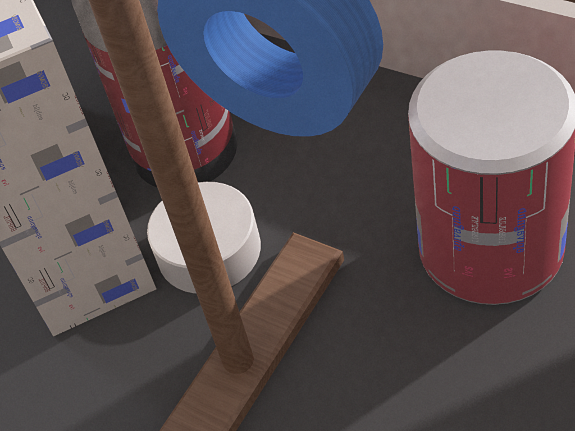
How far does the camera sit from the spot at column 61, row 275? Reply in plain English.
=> Relative to the camera, the spot at column 61, row 275 sits at a depth of 54.7 centimetres.
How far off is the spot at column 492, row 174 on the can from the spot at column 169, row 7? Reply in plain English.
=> The distance from the spot at column 492, row 174 on the can to the spot at column 169, row 7 is 20.2 centimetres.
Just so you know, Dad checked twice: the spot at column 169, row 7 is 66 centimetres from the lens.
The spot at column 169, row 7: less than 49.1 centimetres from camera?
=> No.
